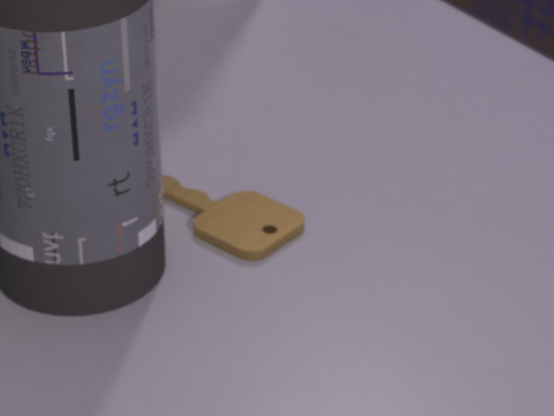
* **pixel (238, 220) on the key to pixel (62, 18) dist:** 3.6 inches
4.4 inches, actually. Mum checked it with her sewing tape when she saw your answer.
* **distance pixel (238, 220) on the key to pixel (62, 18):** 4.4 inches
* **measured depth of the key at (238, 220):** 19 inches
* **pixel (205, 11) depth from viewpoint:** 24.4 inches
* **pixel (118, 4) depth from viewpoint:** 15.7 inches
